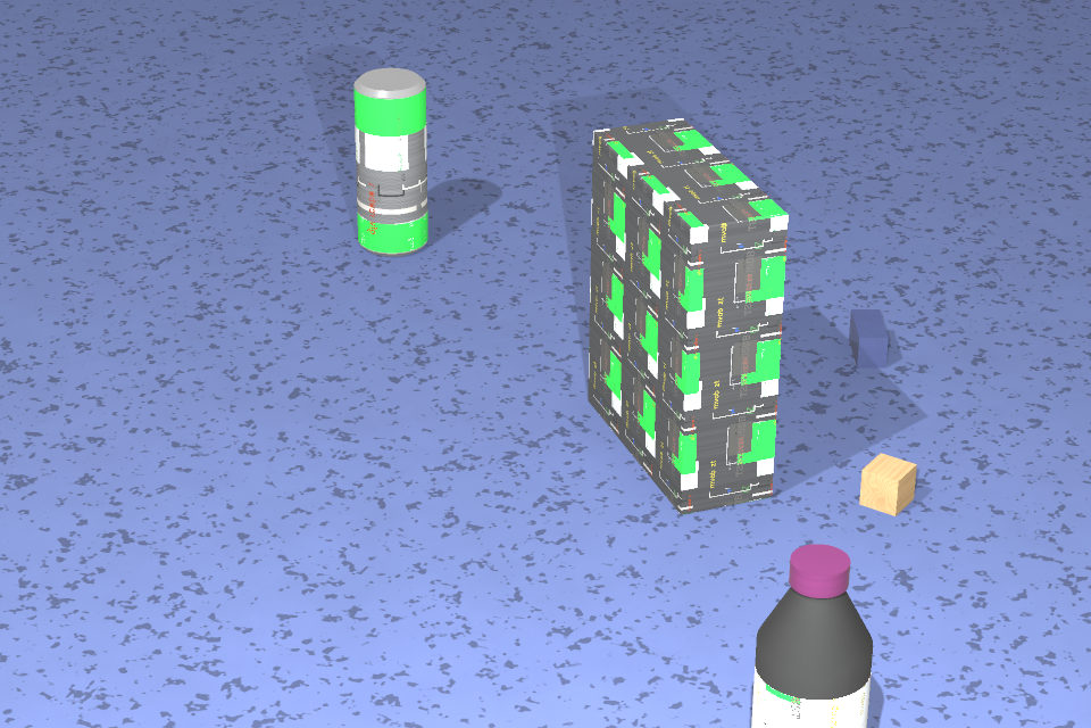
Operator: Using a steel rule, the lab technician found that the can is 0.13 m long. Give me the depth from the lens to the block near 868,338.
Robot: ~1.67 m
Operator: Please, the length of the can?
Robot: 0.13 m
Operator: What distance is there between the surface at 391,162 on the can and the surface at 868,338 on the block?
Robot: ~0.35 m
